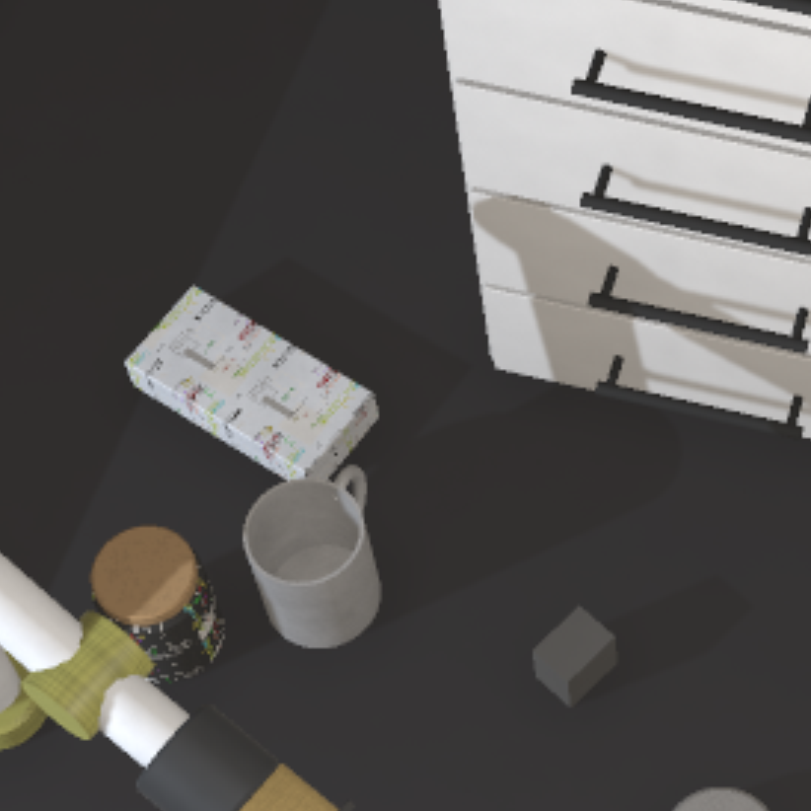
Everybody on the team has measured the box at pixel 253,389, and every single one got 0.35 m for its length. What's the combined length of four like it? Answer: 1.4 m
